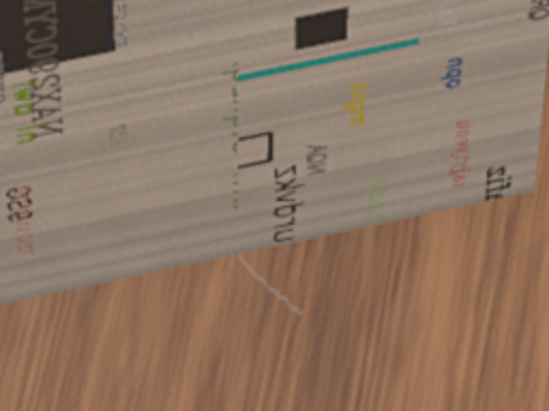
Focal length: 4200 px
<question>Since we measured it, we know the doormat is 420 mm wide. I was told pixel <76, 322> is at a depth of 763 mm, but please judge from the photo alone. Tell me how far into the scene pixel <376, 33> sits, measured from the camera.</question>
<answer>Roughly 592 mm</answer>
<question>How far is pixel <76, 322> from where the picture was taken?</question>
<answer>Roughly 624 mm</answer>
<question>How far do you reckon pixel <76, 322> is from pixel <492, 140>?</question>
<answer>Roughly 67 mm</answer>
